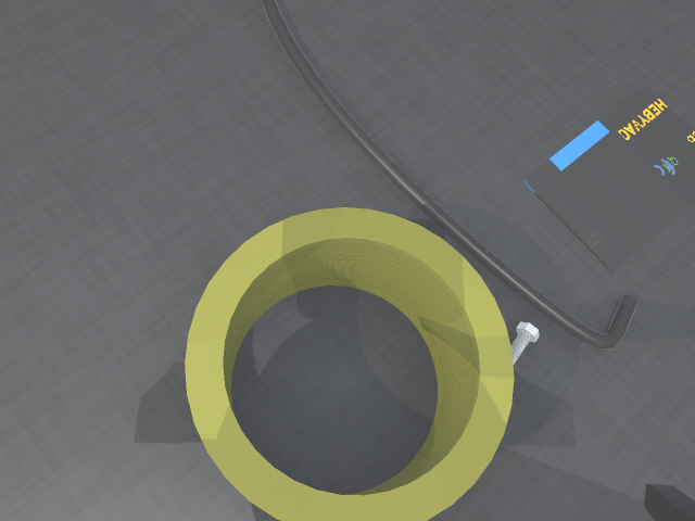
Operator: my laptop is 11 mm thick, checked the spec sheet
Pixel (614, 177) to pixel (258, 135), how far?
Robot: 156 mm
